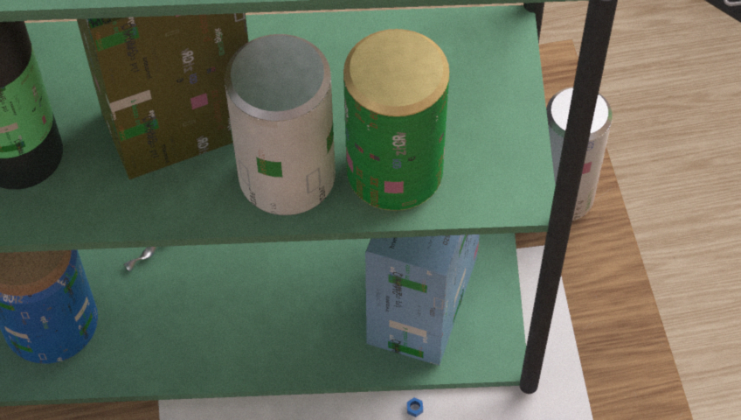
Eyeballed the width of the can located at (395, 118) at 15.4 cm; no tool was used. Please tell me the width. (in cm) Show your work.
Distance from the camera ~ 100.3 cm
Endpoints: (345, 119), (446, 119)
Size in pixels = 446 - 345 = 101 px
Focal length ~ 1580 px
Real size = distance from the camera * size in pixels / focal length = 100.3 * 101 / 1580 = 6.4 cm
